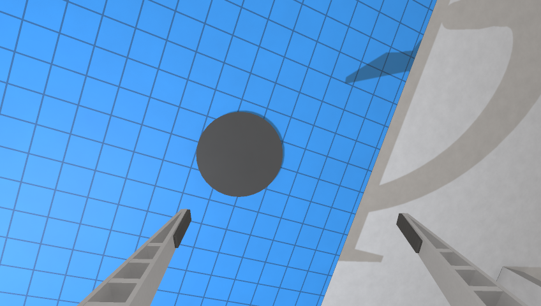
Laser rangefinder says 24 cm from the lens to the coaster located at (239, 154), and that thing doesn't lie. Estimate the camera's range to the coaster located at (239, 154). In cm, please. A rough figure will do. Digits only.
24
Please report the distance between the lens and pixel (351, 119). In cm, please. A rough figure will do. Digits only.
26
